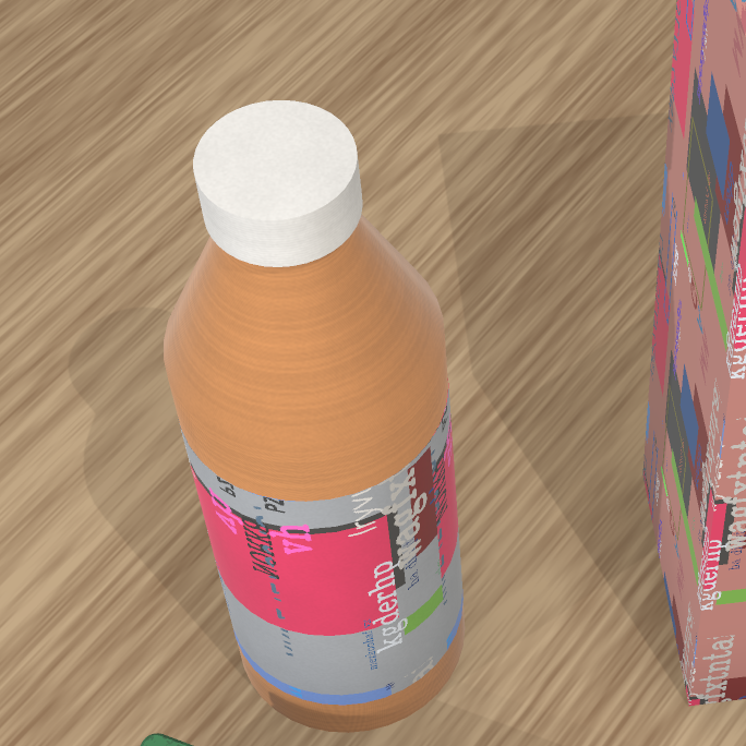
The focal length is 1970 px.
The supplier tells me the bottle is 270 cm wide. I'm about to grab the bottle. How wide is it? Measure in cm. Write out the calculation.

270 cm can't be right, so I'll go by the picture.
Depth ≈ 40.7 cm
Edge pixels: (187, 448), (448, 382)
Span in pixels = sqrt((448 - 187)^2 + (448 - 382)^2) = 269 px
Actual span = depth * span in pixels / focal length = 40.7 * 269 / 1970 = 5.6 cm
